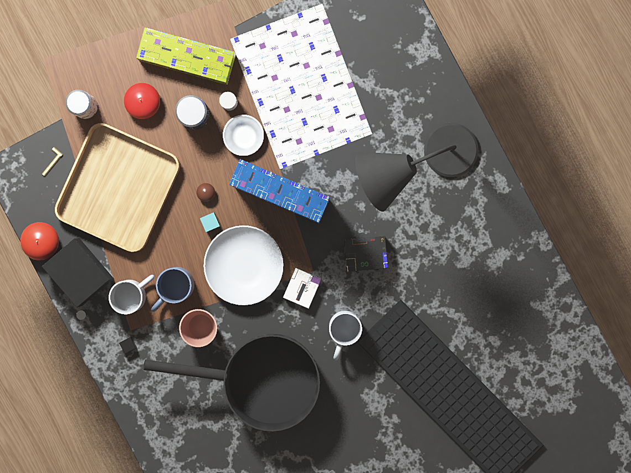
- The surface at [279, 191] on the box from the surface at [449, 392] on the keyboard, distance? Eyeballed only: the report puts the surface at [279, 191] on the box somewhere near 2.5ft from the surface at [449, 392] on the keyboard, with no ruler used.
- approx. 2ft
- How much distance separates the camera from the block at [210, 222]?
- approx. 14.2ft
